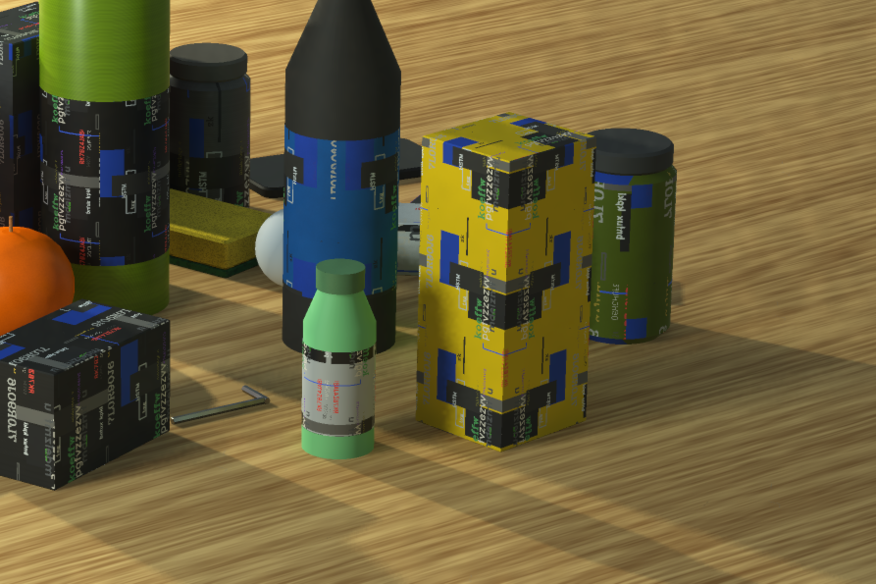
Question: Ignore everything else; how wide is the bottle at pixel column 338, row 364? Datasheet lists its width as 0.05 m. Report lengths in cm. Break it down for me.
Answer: Actual size = 5.0 cm (from the question)
Answer: 5.0 cm
